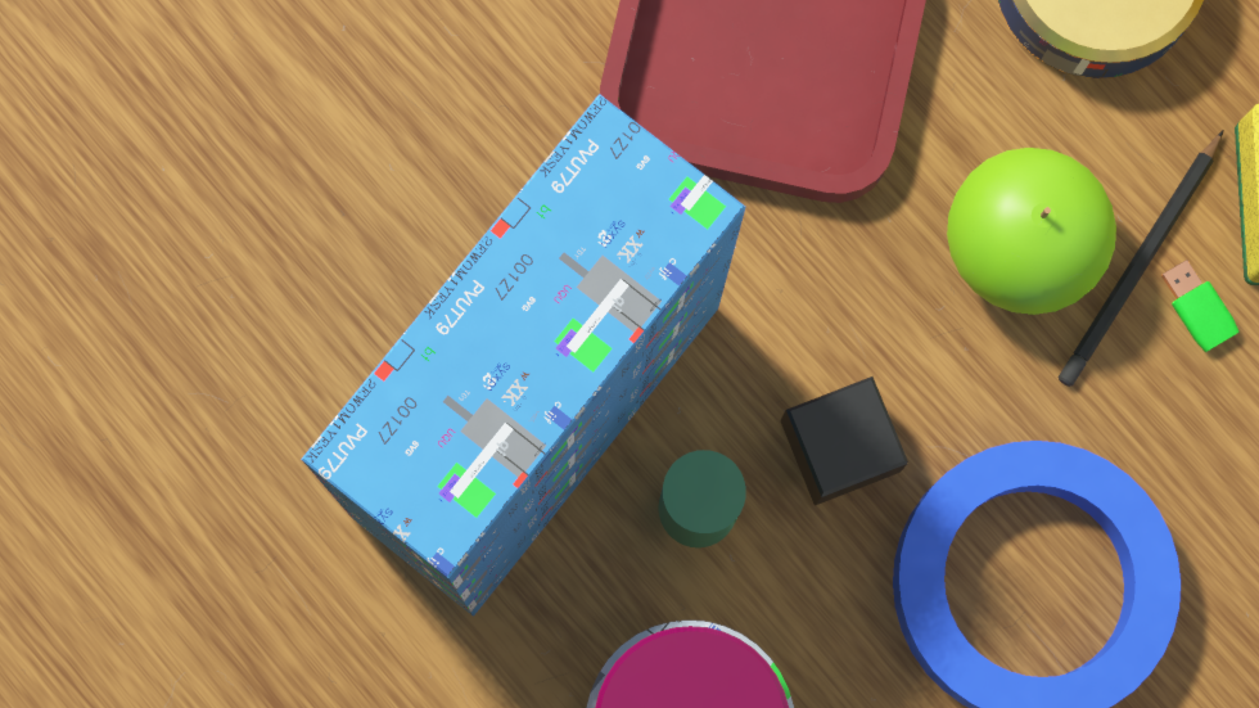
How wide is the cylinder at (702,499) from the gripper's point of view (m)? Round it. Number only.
0.03
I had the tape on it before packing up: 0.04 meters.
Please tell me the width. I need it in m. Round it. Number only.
0.04
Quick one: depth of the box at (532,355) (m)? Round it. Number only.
1.21
